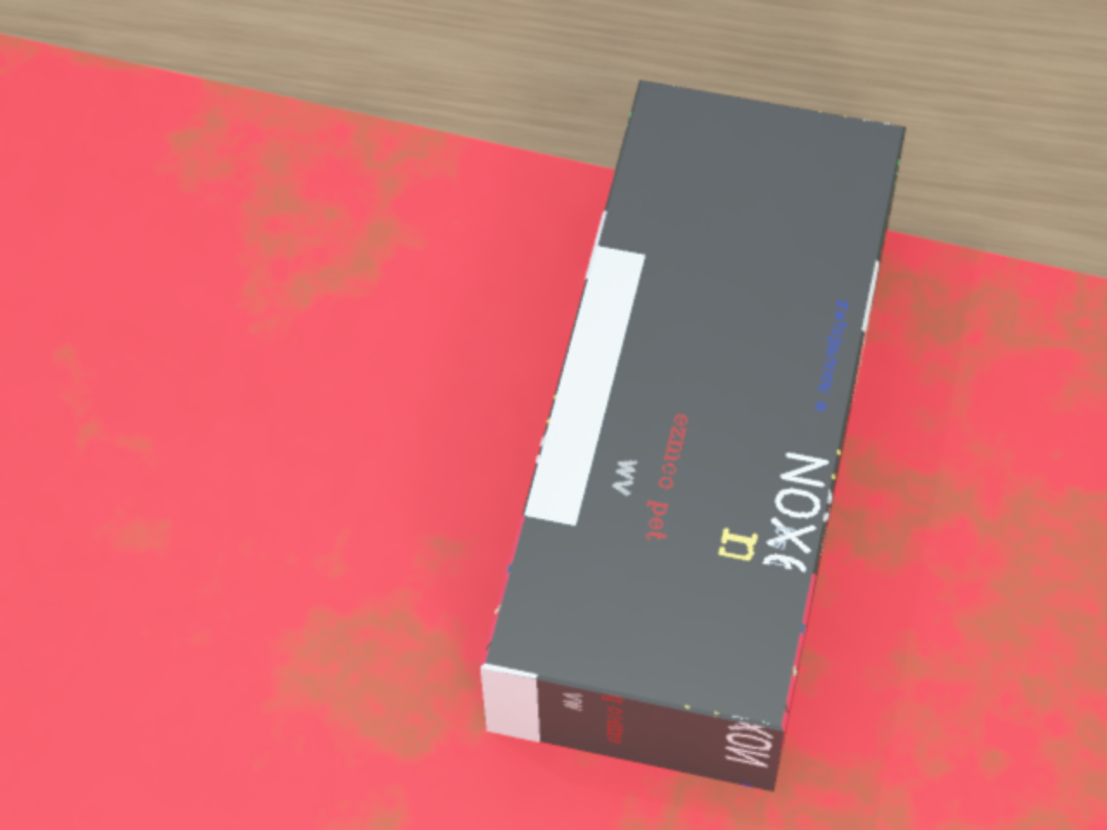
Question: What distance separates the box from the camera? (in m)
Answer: ~0.569 m

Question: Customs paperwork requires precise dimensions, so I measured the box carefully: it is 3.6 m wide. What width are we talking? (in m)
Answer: Roughly 0.067 m. The 3.6 m figure must have the wrong number or unit.

